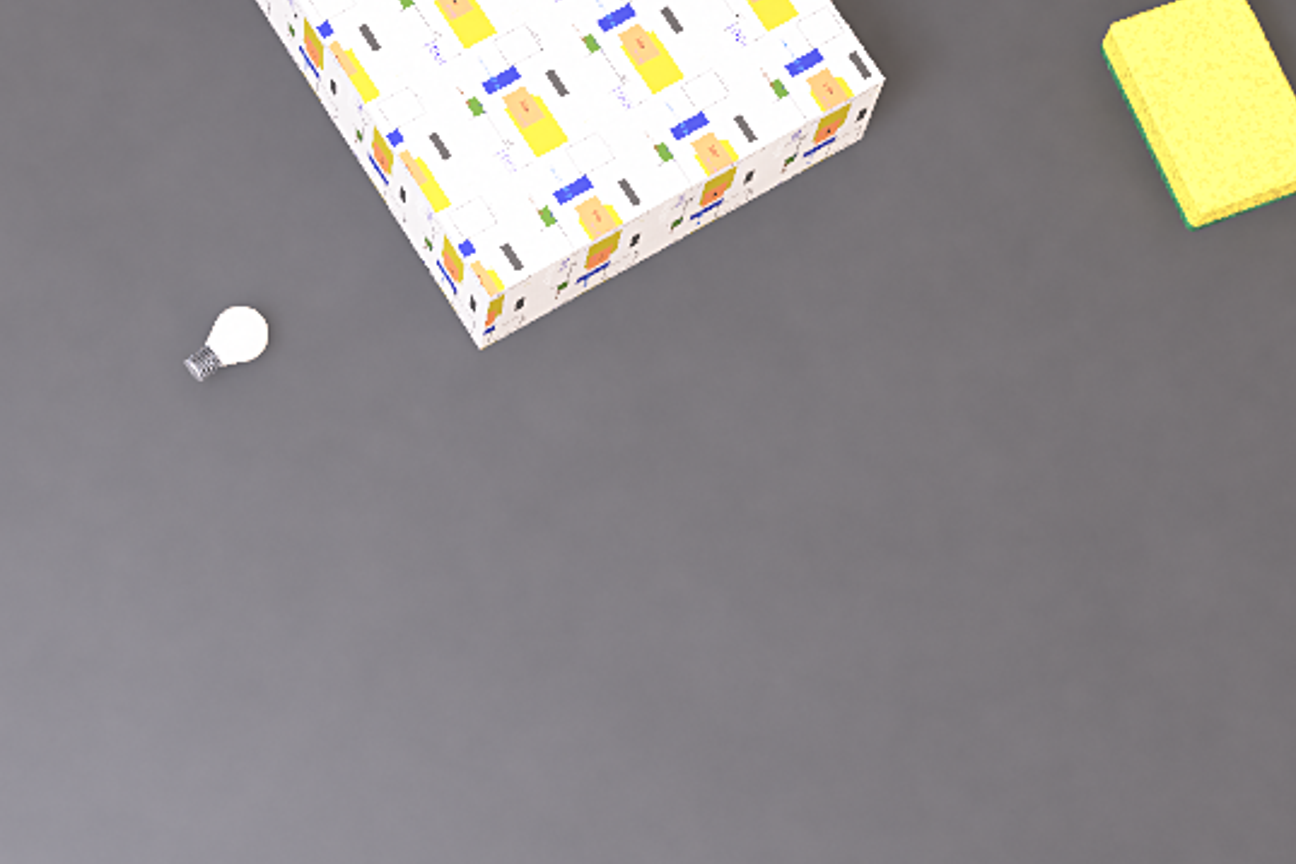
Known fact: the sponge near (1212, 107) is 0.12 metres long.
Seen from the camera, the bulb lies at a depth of 2.06 metres.
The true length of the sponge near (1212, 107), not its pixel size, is 0.12 metres.
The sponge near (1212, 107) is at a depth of 2.1 metres.
